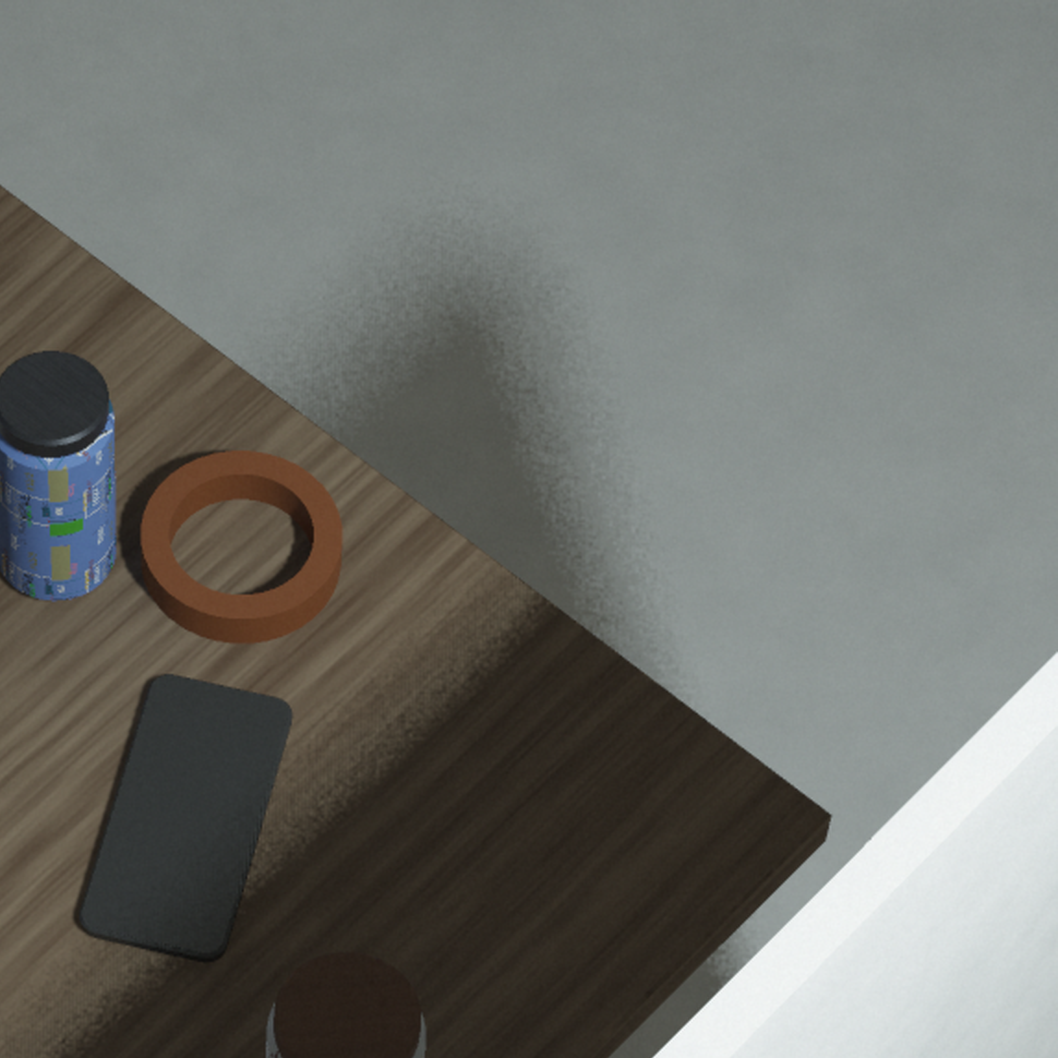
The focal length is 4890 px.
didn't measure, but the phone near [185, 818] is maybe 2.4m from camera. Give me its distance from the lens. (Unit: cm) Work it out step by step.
Physical size ≈ 7.7 cm
Edge pixels: (114, 797), (258, 838)
Size in pixels = √((258 - 114)² + (838 - 797)²) = 150 px
Depth = focal length × physical size / size in pixels = 4890 × 7.7 / 150 = 251.0 cm
